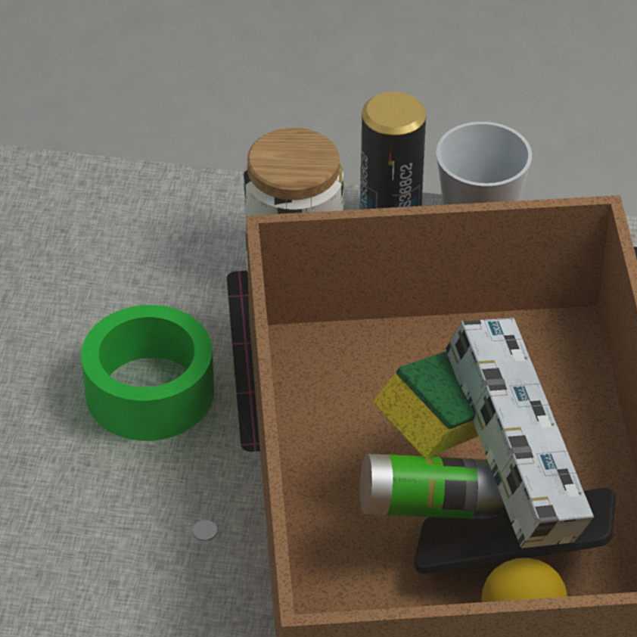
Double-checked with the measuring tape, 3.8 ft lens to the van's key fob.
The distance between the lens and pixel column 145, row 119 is 10.1 ft.
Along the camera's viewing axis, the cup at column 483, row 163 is 6.3 ft out.
